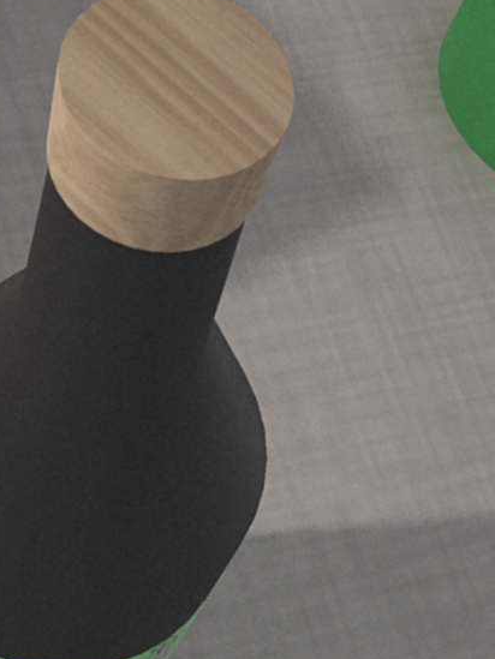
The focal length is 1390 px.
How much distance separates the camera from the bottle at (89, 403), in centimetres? 22.3
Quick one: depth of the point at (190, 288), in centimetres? 19.6
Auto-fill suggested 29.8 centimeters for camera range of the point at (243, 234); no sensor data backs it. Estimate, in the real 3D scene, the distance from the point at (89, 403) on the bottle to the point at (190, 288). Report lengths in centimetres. 3.7
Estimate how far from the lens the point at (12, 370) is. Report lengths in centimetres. 22.8
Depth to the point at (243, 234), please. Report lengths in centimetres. 53
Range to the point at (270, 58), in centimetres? 18
